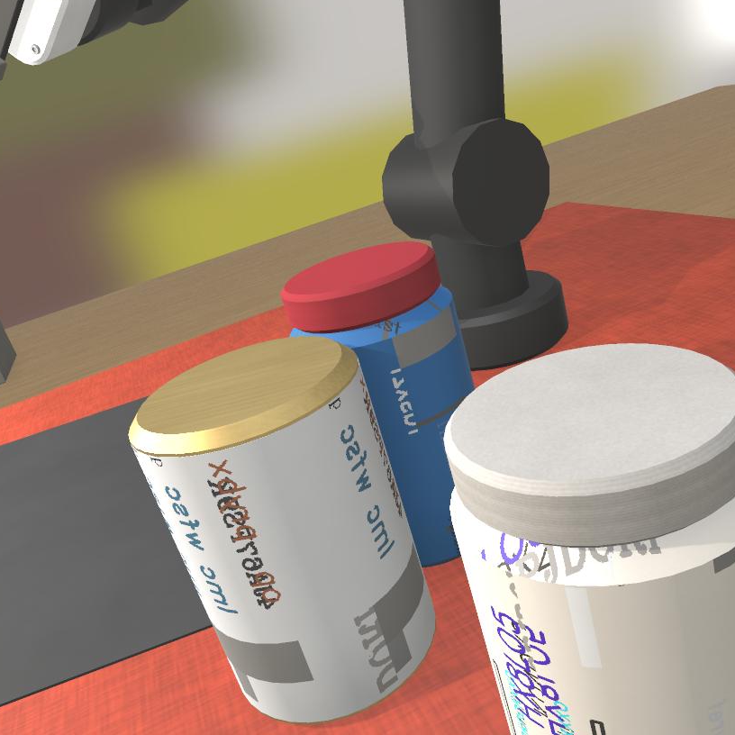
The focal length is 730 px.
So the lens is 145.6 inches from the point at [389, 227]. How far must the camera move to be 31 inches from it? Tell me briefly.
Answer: Going by the figure you gave, it's 114.6 inches.
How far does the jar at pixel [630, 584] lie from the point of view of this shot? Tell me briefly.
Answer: Depth: 4.6 inches.
